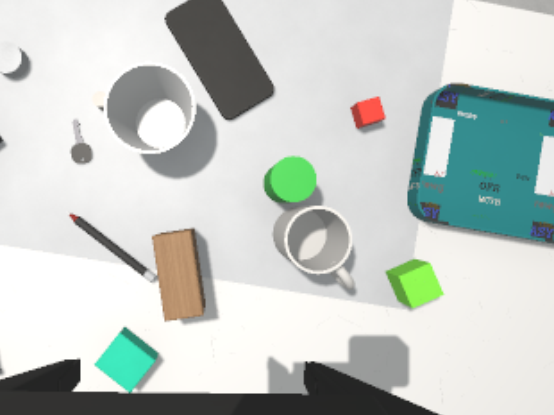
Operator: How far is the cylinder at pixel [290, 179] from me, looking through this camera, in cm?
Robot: 42.6 cm.
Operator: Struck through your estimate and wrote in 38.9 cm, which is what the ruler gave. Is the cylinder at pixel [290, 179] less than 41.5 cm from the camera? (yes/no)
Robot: Yes.
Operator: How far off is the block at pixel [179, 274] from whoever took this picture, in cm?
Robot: 38.9 cm.
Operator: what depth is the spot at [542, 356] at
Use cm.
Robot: 49.7 cm.
